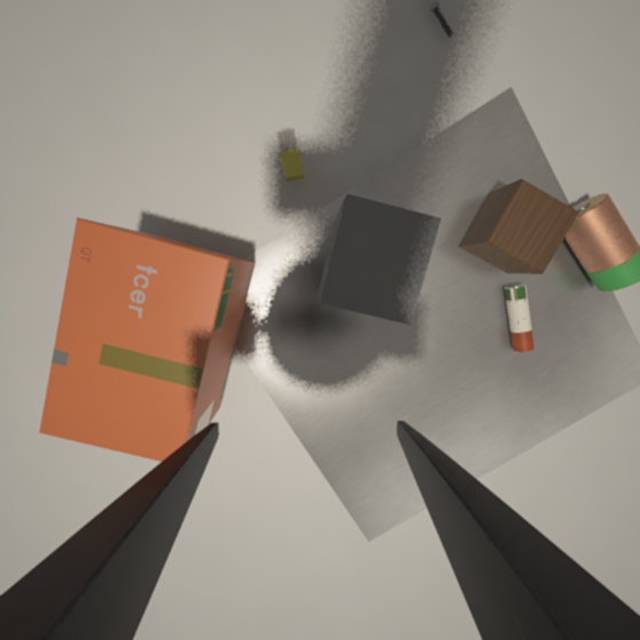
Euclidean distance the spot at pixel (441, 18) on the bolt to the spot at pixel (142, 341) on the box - 11.3 in
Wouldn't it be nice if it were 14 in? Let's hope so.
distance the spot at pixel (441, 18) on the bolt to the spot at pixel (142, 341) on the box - 11.3 in
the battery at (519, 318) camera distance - 10.2 in
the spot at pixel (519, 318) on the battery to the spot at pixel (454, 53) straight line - 7.7 in
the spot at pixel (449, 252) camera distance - 10.4 in
